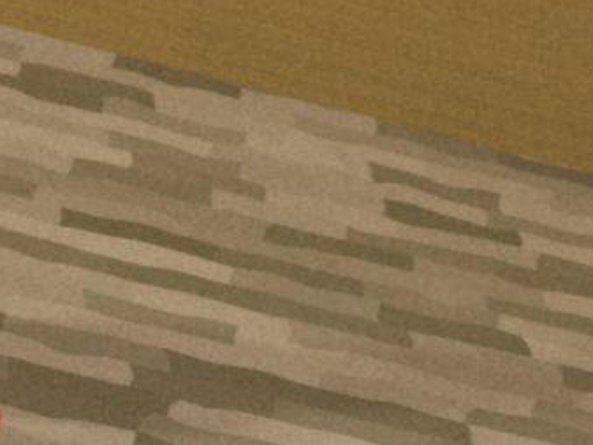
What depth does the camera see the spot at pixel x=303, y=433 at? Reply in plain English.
That's 1.73 meters.

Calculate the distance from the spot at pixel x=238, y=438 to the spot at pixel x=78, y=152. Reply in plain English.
0.32 meters or so.

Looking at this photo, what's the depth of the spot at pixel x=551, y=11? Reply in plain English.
Maybe 2.11 meters.

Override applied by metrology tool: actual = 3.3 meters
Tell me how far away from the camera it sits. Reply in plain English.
I'll go with the given 3.3 meters.

